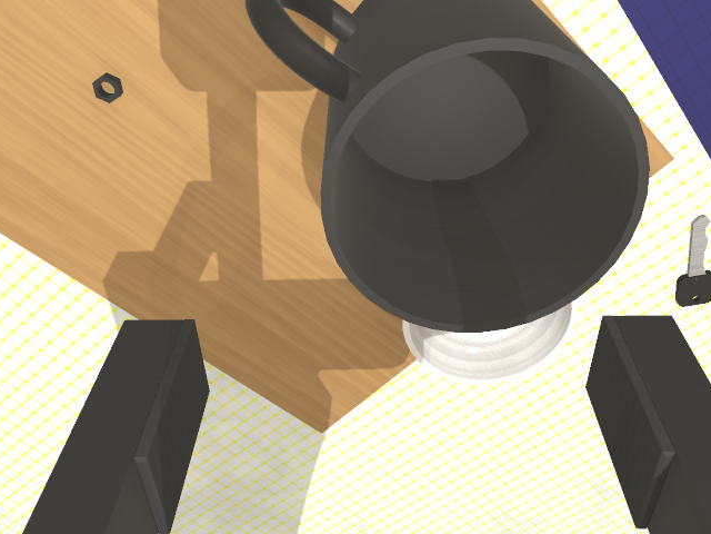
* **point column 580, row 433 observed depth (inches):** 15.3
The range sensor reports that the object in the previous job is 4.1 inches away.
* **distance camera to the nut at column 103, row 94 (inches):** 10.8
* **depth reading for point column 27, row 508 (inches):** 16.6
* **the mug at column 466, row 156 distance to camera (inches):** 11.3
